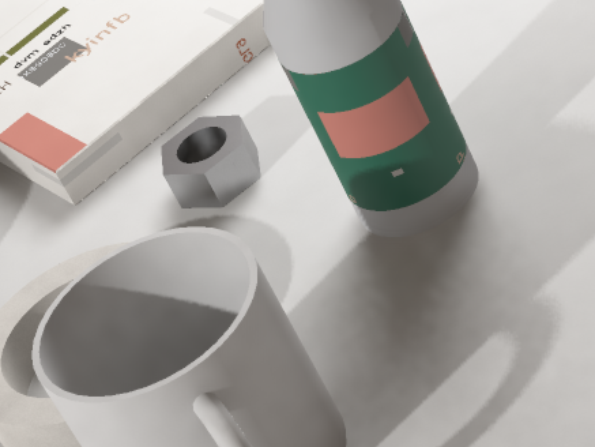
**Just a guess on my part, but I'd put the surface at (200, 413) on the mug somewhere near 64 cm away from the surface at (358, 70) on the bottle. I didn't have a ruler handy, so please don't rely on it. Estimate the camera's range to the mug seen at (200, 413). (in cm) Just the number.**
89.1

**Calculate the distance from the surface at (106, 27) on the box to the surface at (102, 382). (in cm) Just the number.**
29.7

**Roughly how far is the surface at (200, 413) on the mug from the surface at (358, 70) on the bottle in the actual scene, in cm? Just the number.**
17.5

